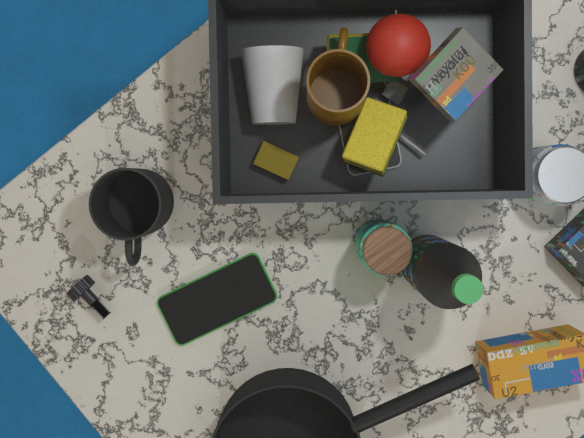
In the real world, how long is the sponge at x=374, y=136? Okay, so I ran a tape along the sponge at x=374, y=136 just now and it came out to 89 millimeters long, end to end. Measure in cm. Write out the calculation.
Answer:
Actual span: about 8.9 cm (as stated)
There's nothing to calculate: the length is 8.9 cm.
